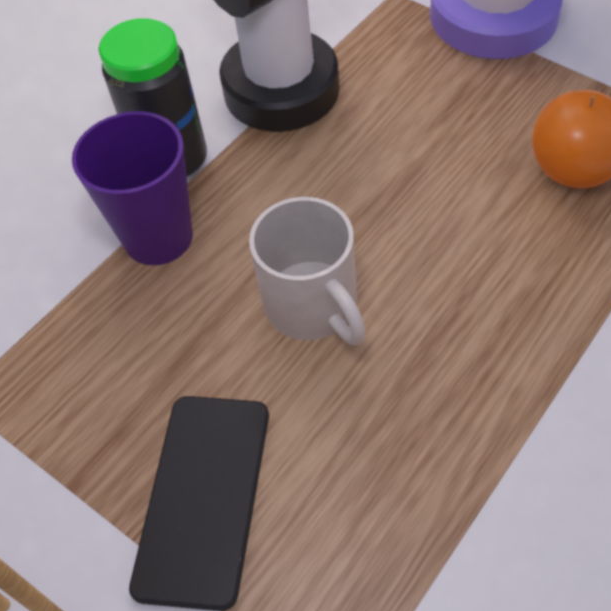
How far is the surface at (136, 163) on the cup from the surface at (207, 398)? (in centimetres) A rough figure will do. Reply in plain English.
Roughly 20 cm.
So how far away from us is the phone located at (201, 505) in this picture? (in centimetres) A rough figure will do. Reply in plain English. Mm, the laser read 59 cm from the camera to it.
59 cm, going by the figure you gave.
